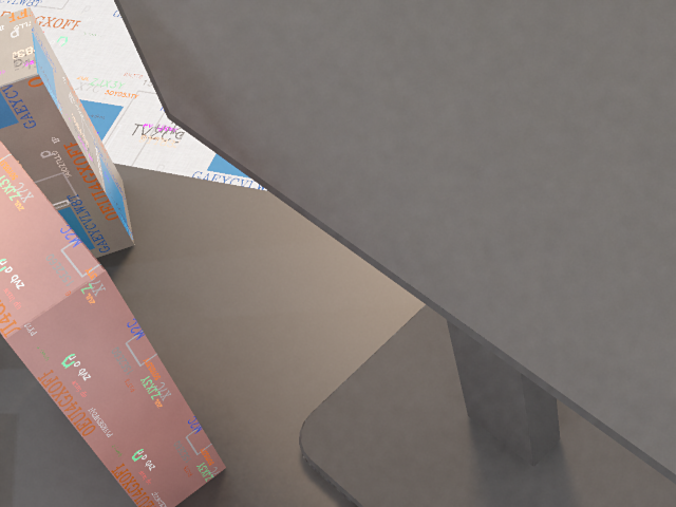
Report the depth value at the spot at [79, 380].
61.8 cm
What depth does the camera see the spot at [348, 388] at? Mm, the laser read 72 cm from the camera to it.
72 cm
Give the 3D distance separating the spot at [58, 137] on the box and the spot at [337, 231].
23.3 cm
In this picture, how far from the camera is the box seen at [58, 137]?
74.5 cm
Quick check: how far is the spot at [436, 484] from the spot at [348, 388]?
8.8 cm
